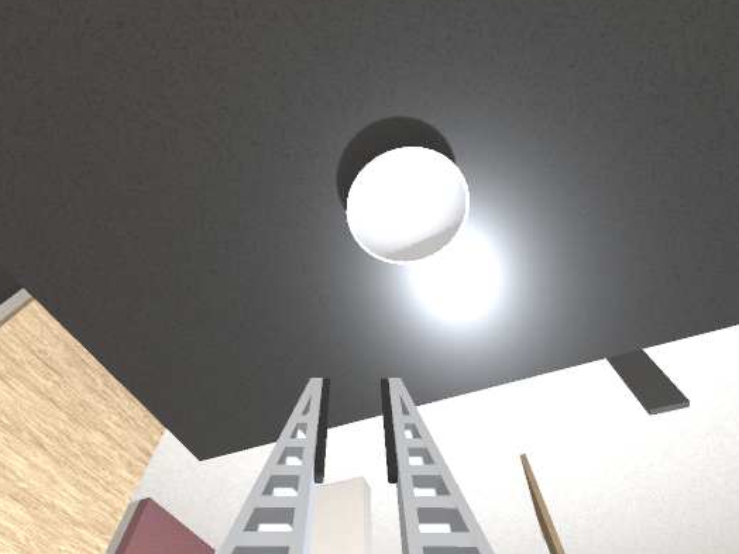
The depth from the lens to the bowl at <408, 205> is 440 mm.
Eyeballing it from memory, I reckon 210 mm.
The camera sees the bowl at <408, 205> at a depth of 440 mm.
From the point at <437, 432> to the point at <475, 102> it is 1901 mm.
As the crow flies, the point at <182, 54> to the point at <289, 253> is 219 mm.
